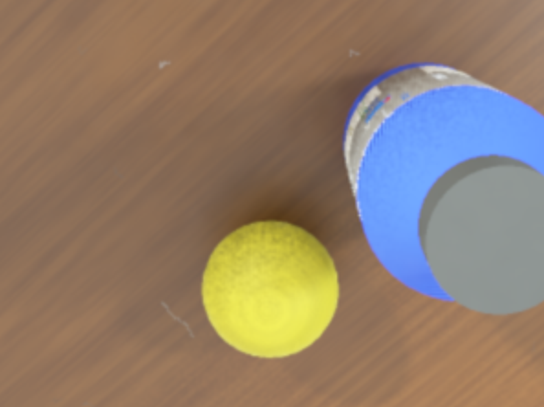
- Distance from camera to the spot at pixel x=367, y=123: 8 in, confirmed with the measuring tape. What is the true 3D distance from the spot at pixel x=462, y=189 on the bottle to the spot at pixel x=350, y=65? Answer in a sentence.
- I get 4.2 in.
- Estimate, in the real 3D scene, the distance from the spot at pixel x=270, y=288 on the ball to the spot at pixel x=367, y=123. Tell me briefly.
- 1.9 in
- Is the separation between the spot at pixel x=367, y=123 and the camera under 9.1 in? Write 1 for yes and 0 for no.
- 1
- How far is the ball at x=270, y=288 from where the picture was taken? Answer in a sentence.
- The depth is 8.8 in.
